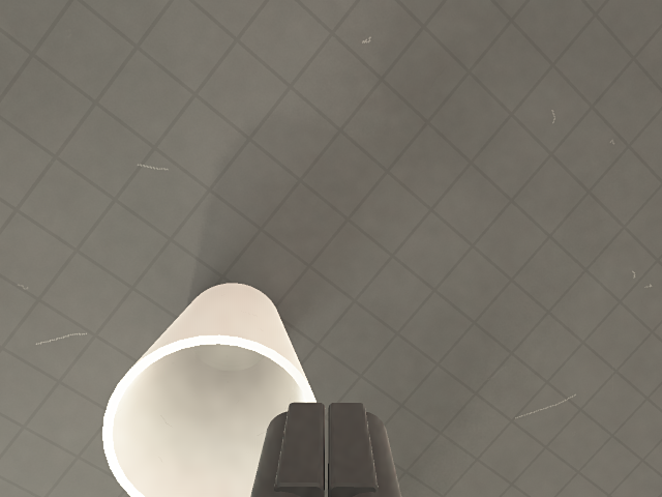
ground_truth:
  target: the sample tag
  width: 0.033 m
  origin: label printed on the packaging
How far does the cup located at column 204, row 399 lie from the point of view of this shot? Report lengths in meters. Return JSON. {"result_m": 0.224}
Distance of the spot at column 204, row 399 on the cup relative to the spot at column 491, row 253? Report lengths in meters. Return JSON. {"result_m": 0.166}
